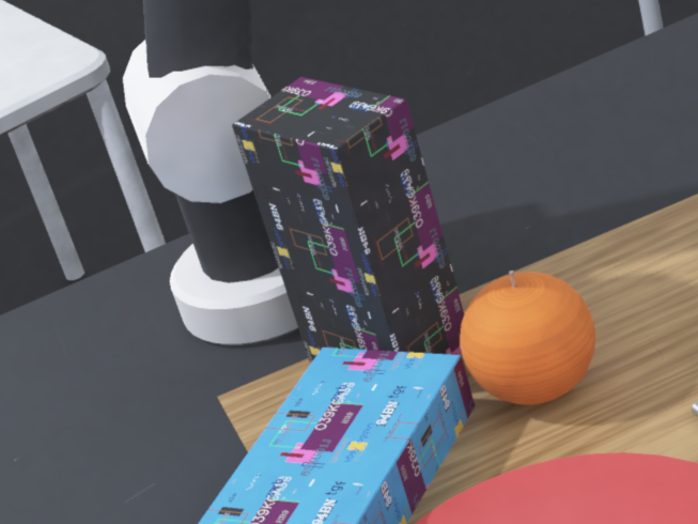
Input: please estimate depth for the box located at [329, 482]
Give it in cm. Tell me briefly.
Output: About 97.8 cm.
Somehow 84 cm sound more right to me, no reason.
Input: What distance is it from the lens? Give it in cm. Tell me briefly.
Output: It's 97.8 cm away.
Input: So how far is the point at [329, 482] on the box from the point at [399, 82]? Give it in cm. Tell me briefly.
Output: It's about 213.9 cm.
